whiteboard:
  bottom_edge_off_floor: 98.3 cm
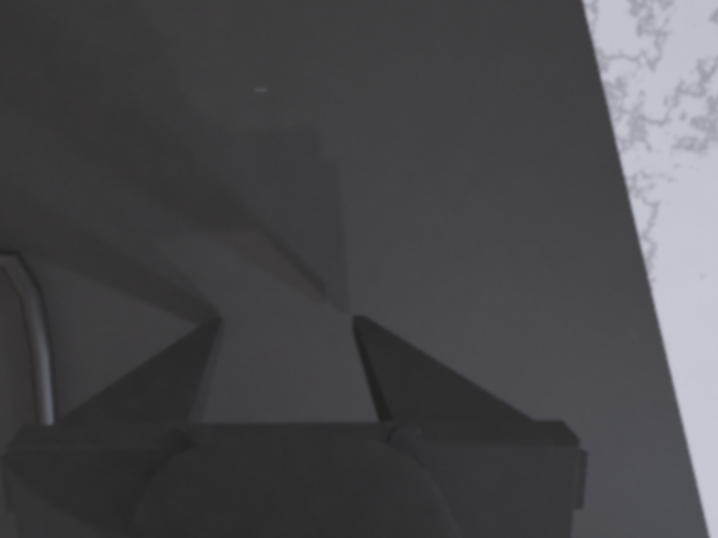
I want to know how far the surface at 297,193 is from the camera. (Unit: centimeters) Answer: 14 cm.
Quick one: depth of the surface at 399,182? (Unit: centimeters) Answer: 14.7 cm.
